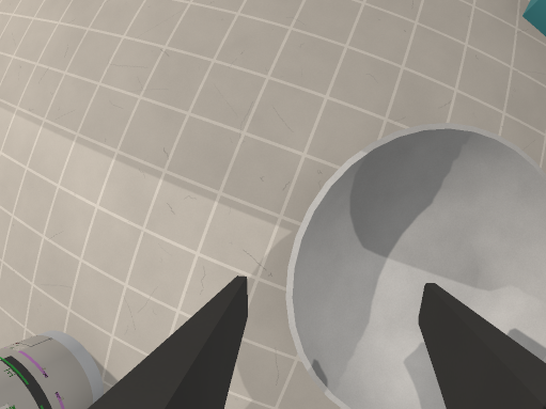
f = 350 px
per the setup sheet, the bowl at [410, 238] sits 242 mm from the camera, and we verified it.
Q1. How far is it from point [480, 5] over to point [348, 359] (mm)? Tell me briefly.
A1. It comes to 329 mm.

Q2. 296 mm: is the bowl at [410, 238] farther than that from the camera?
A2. Nope.

